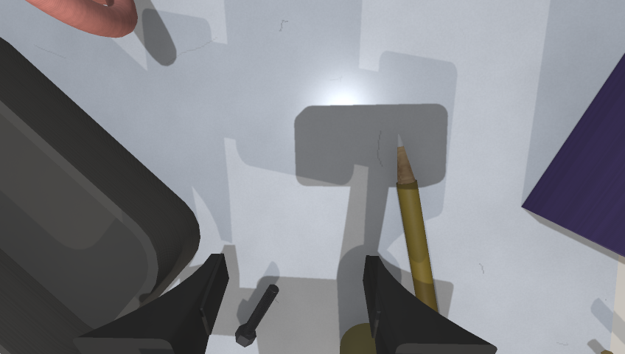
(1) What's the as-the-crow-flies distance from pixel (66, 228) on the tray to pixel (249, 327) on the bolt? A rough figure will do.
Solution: 5 in
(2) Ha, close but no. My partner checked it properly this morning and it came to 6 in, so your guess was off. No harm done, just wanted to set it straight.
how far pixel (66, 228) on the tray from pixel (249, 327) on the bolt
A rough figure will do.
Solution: 6 in
